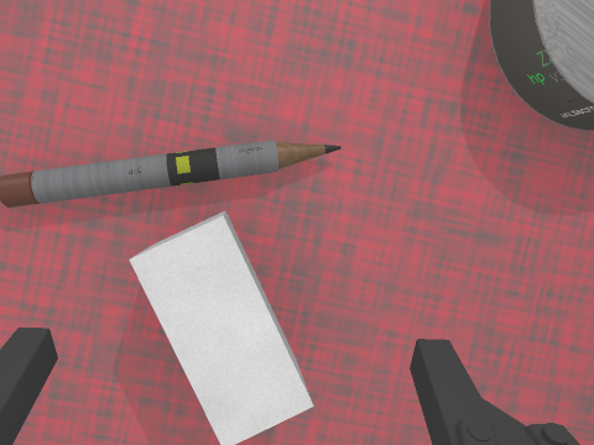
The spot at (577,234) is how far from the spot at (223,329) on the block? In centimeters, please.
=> 14.7 cm
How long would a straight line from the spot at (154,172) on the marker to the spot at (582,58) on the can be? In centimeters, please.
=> 14.3 cm
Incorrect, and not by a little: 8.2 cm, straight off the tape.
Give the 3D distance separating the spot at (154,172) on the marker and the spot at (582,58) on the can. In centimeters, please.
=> 8.2 cm
